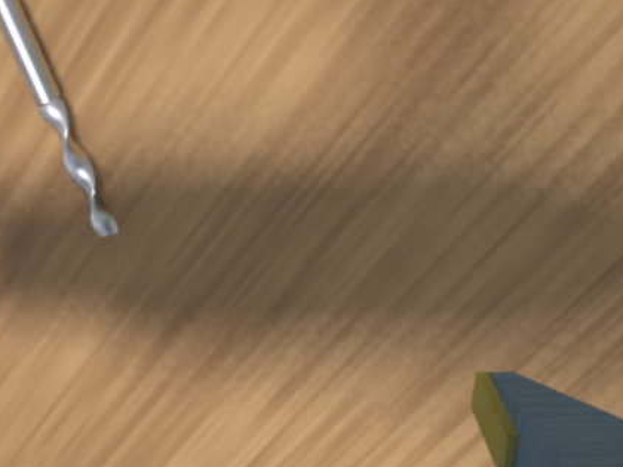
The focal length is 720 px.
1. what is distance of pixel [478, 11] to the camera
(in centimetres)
17.3
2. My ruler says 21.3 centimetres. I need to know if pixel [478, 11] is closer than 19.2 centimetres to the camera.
no
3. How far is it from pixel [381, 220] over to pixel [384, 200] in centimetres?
0.7
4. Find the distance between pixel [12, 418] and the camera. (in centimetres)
26.6
